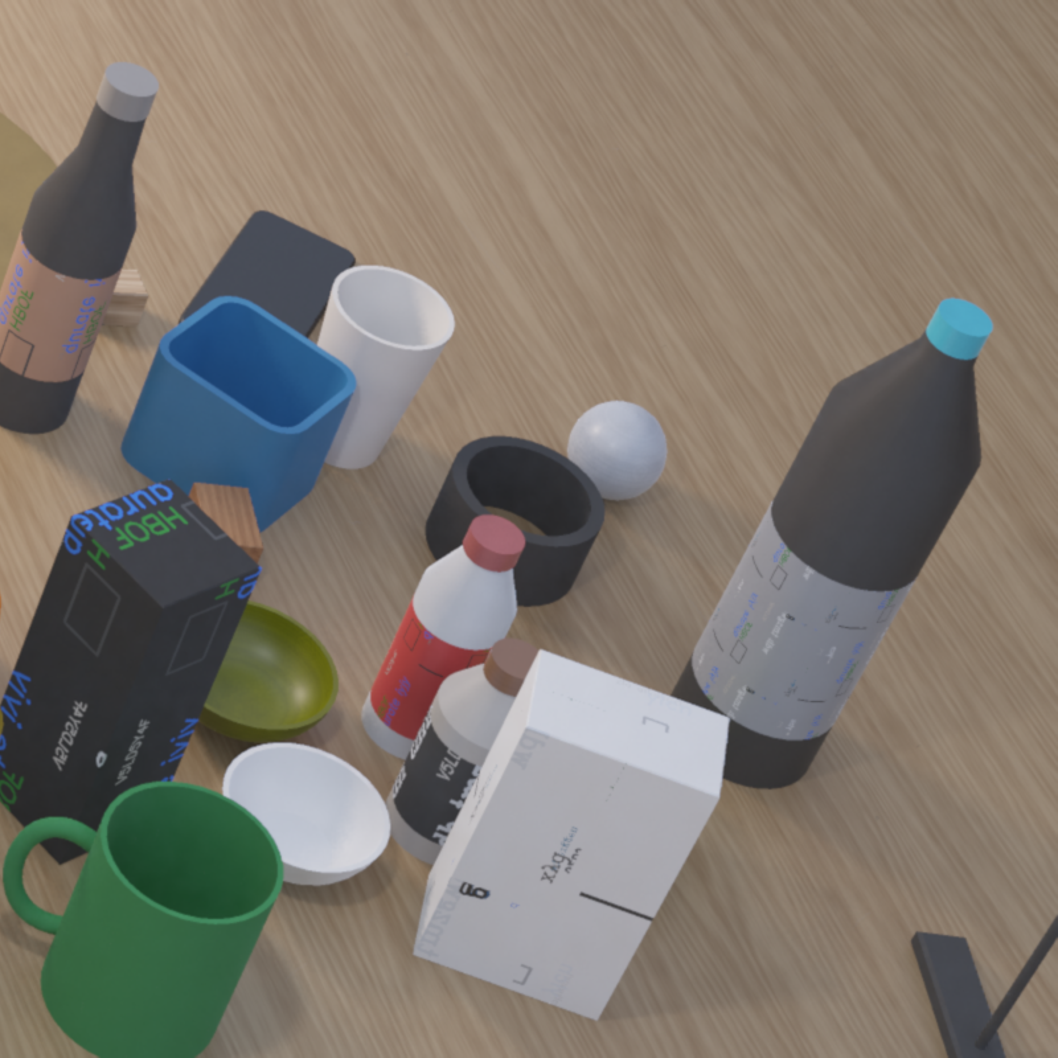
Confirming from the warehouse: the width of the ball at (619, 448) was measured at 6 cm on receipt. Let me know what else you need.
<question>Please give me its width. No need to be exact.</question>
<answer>6 cm</answer>
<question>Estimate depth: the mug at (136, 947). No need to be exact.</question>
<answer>Approximately 213 cm</answer>
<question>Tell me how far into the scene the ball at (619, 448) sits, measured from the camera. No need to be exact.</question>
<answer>Approximately 265 cm</answer>
